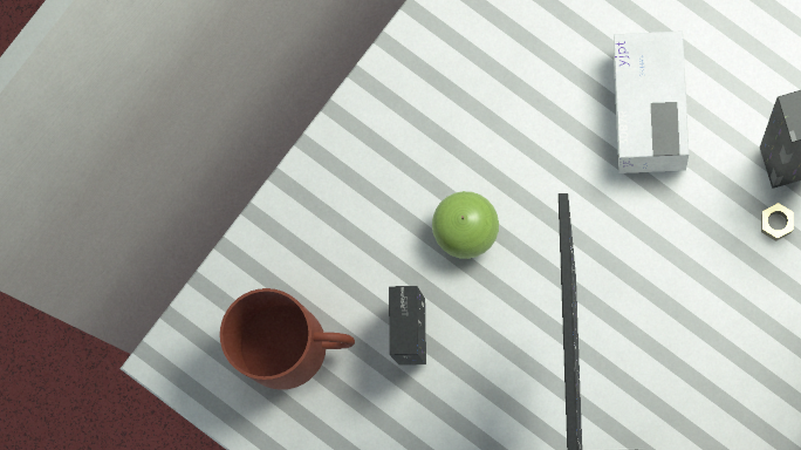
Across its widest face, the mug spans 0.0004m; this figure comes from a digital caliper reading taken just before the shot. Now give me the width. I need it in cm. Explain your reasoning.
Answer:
0.0004m can't be right, so I'll go by the picture.
Depth ≈ 184.5 cm
Endpoints: (227, 308), (318, 369)
Size in pixels = √((318 - 227)² + (369 - 308)²) = 110 px
Focal length ≈ 1830 px
Actual size = depth × size in pixels / focal length = 184.5 × 110 / 1830 = 11.1 cm
